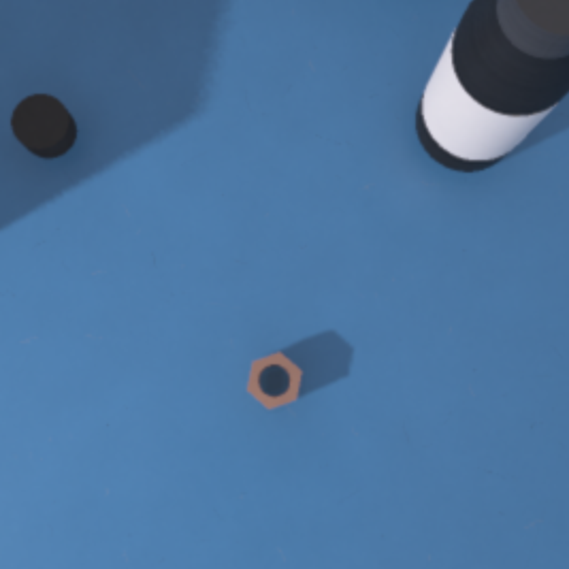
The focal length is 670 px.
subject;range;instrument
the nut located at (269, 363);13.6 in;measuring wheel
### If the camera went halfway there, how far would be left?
Going by the figure you gave, it's 6.8 in.

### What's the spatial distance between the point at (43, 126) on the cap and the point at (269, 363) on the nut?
Straight line: 6.8 in.

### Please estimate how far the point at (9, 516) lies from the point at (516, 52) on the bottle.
12.8 in

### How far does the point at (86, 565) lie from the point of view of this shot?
The camera is 13.4 in from the point at (86, 565).

